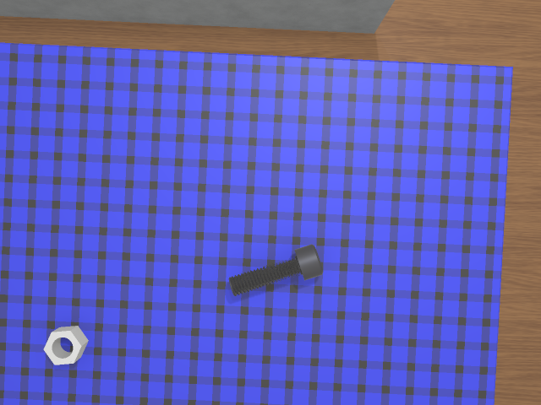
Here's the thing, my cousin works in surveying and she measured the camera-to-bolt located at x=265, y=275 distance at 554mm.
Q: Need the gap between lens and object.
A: 554mm
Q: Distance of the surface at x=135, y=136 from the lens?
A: 582mm
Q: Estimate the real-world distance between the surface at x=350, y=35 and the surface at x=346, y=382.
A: 1238mm
